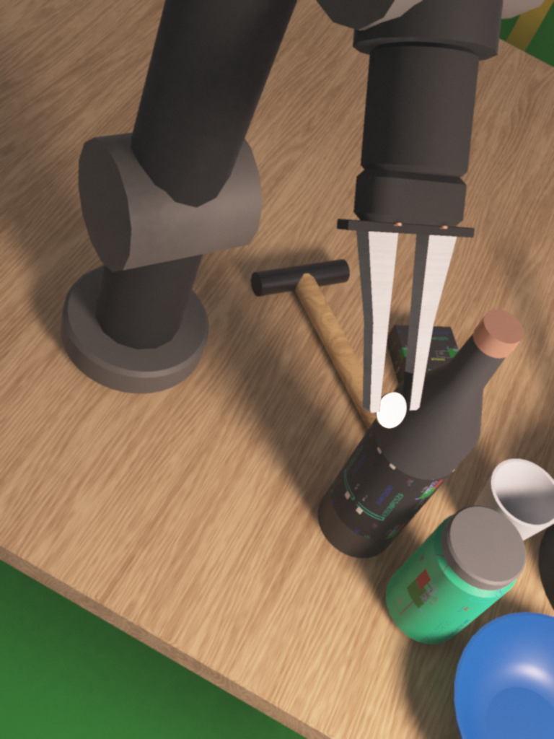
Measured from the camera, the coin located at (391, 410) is 57.6 cm away.
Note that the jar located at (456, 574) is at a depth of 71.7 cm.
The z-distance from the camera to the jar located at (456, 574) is 71.7 cm.
